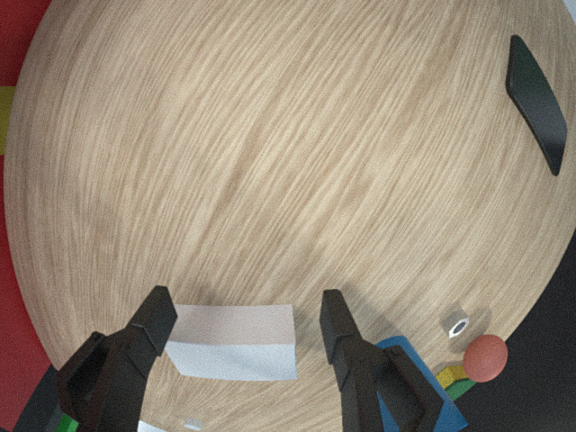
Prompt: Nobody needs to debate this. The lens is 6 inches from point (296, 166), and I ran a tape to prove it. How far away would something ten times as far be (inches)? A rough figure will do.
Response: 60 inches.

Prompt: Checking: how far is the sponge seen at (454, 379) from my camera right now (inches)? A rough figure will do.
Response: 10 inches.

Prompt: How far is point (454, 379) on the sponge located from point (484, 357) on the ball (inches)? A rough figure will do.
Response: 4 inches.

